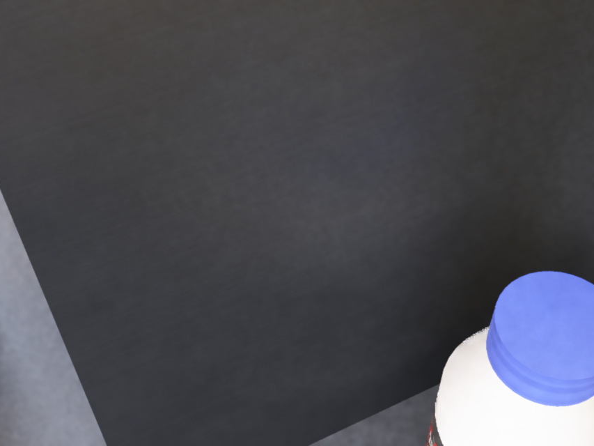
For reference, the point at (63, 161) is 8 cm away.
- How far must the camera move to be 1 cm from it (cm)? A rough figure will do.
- 7 cm
